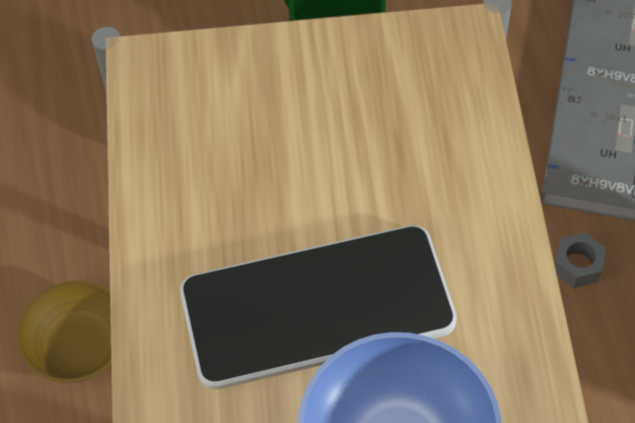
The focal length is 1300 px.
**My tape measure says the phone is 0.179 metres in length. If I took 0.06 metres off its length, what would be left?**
0.119 metres.

